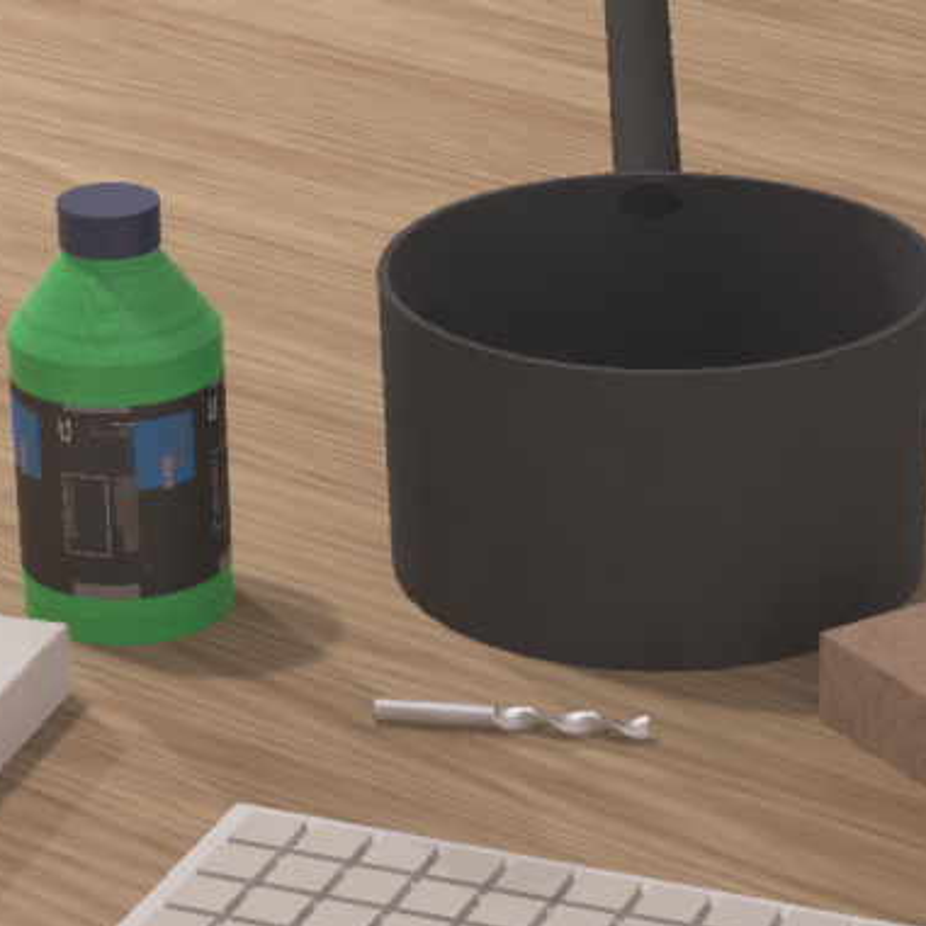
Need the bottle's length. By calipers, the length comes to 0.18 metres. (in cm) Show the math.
Actual span ≈ 18.0 cm (as stated)
There's nothing to calculate: the length is 18.0 cm.
